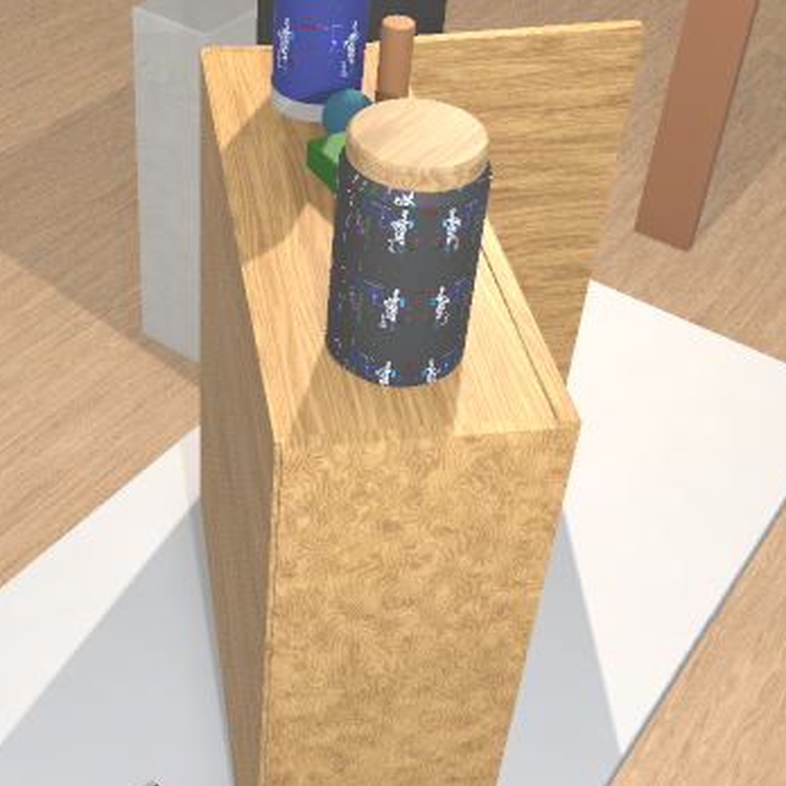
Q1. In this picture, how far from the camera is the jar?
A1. Approximately 69.8 cm.

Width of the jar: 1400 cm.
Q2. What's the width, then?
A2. That 1400 cm doesn't fit this picture. I'd estimate 7.9 cm.

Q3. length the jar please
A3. Approximately 15.9 cm.

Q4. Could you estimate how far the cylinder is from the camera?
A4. That's 97.7 cm.

